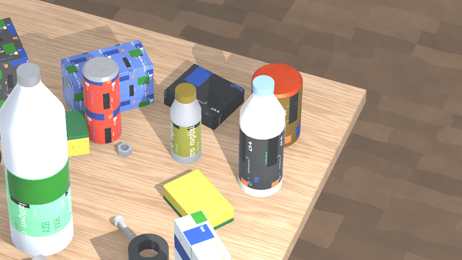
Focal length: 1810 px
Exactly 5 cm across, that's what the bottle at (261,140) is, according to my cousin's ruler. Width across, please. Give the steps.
Actual span = 5.0 cm (from the question)
So the width is 5.0 cm.
